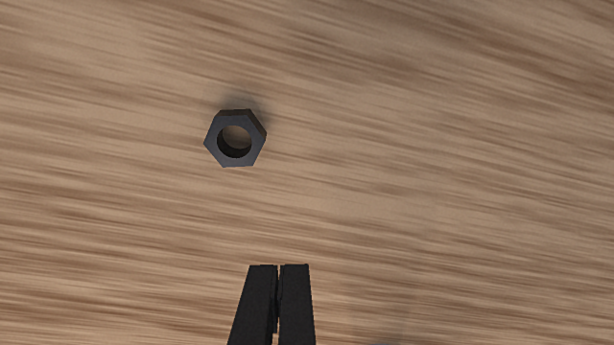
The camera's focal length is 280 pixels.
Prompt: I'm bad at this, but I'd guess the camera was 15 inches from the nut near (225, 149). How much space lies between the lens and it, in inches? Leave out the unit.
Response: 8.4

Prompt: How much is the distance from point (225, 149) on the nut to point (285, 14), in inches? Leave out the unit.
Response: 4.1

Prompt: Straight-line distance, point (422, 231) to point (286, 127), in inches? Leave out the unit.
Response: 6.6

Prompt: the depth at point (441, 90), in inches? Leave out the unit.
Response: 8.6

